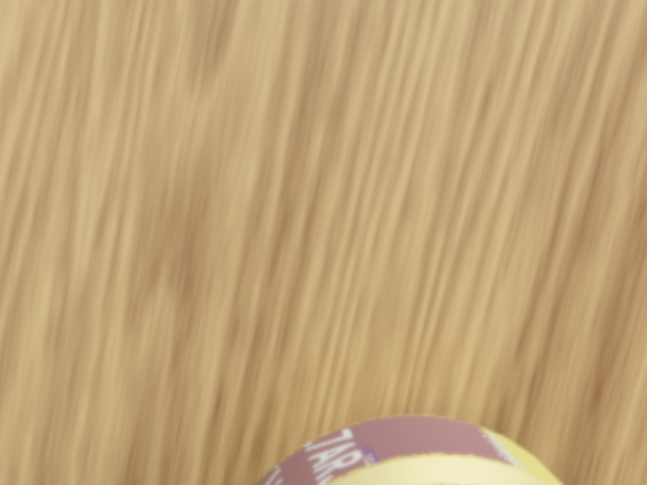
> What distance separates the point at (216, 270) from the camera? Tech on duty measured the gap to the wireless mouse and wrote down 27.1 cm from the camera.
It's 23.5 cm away.
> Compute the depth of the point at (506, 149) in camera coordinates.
23.9 cm or so.
